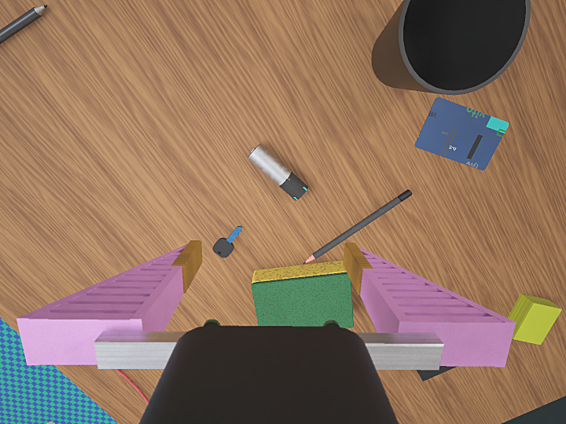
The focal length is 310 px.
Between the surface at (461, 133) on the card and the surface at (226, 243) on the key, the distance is 28.6 centimetres.
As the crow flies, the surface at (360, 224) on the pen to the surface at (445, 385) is 28.3 centimetres.
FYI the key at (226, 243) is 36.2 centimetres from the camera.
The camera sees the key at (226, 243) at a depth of 36.2 centimetres.
